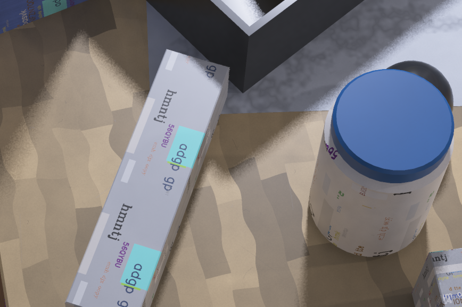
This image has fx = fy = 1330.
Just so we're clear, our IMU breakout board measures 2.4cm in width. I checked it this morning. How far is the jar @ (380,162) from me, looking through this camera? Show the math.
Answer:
True size ≈ 7.6 cm
Opposite edges: (320, 142), (440, 182)
Size in pixels = sqrt((440 - 320)^2 + (182 - 142)^2) = 126 px
Distance from the camera = focal length * true size / size in pixels = 1330 * 7.6 / 126 = 80.2 cm
